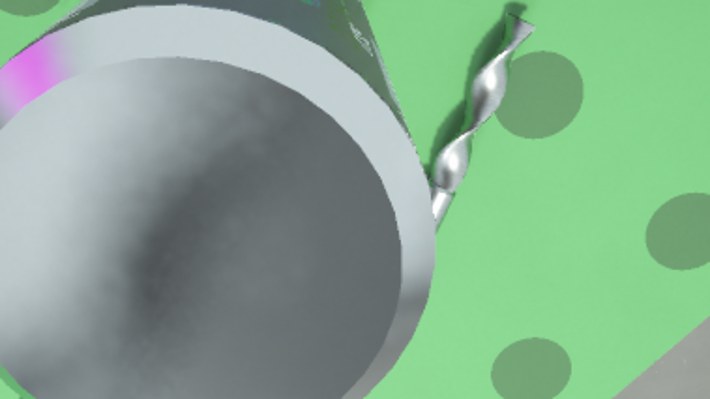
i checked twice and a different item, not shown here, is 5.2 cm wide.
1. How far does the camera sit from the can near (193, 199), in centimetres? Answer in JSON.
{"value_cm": 8.5}
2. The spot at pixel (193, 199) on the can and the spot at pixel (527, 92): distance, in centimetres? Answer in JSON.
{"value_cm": 15.3}
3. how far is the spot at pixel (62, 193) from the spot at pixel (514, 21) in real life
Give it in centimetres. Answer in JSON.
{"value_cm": 14.9}
